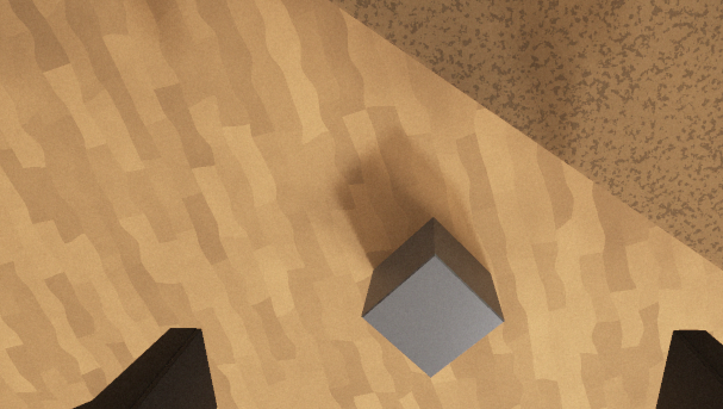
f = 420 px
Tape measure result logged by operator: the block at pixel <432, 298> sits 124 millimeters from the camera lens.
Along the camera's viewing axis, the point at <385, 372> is 173 millimeters out.
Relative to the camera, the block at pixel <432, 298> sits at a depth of 124 millimeters.
